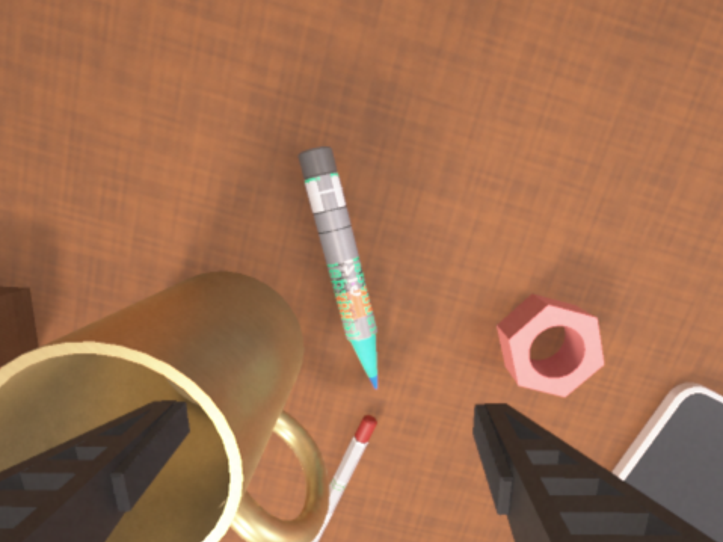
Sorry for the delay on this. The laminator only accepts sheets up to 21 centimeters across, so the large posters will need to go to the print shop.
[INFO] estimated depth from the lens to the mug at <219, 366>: 12.1 centimeters
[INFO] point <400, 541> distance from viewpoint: 22.1 centimeters
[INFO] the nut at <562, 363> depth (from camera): 18.6 centimeters
